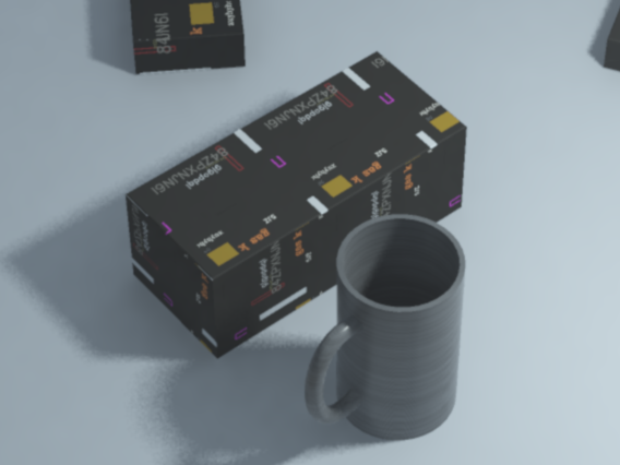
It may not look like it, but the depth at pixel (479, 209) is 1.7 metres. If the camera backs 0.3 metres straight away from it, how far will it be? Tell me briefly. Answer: Going by the figure you gave, it's 2 metres.
